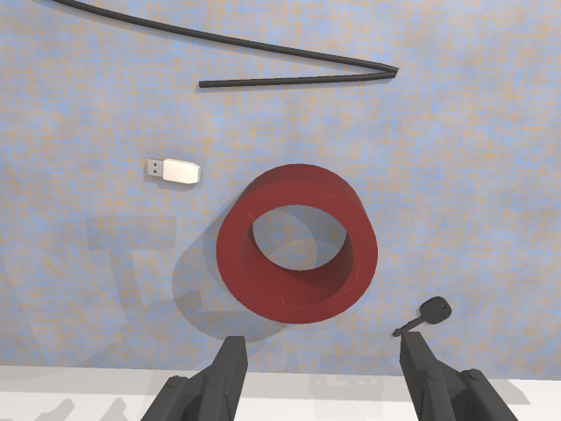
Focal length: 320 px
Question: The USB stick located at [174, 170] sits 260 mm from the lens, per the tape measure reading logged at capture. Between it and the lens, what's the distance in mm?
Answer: 260mm

